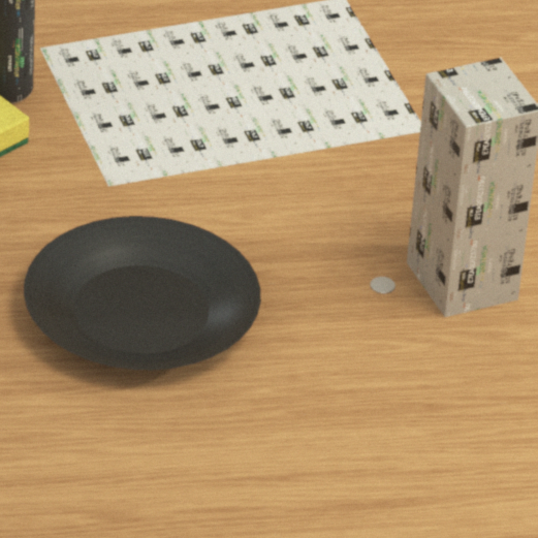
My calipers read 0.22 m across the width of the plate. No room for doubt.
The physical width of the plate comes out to 0.22 m.
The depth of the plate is 3.56 m.
